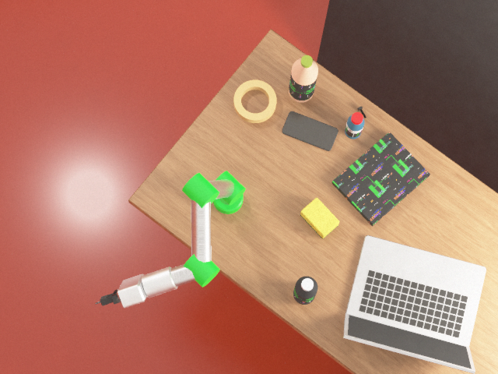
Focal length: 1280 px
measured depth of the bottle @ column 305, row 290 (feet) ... 10.4
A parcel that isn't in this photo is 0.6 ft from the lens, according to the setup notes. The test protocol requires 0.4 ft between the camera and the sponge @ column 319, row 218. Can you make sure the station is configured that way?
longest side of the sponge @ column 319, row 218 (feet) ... 0.3
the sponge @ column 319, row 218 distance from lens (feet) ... 10.9
